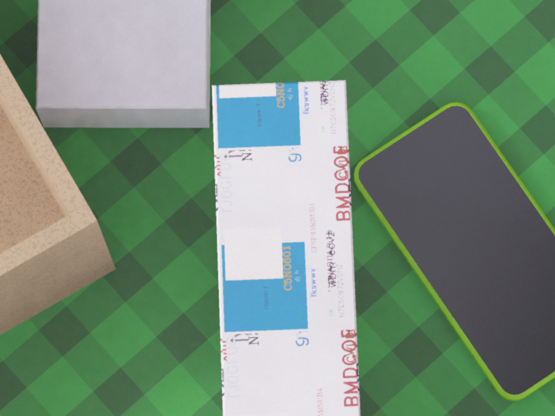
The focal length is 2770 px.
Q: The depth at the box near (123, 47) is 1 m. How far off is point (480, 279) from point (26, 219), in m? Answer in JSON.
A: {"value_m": 0.17}
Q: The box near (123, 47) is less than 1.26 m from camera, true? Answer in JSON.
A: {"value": true}
